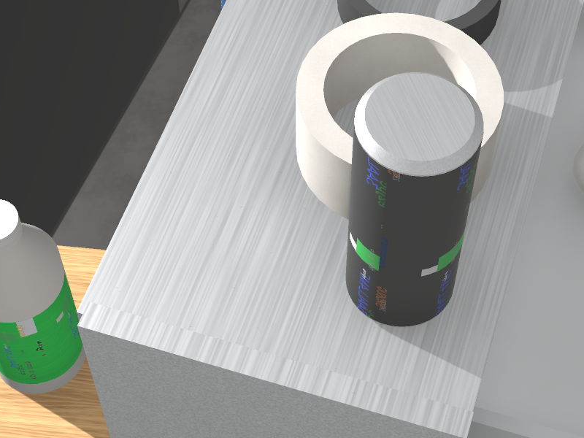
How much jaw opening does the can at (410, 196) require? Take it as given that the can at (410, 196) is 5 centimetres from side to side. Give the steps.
Real span ≈ 5.0 cm (from the question)
So the width is 5.0 cm.
